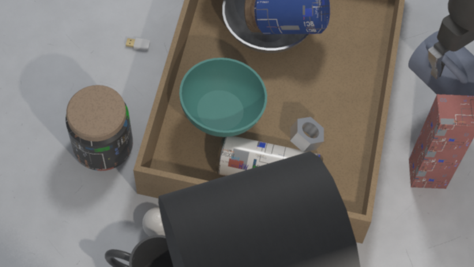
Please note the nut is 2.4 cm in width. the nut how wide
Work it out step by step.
Physical size ≈ 2.4 cm (given)
There's nothing to calculate: the width is 2.4 cm.
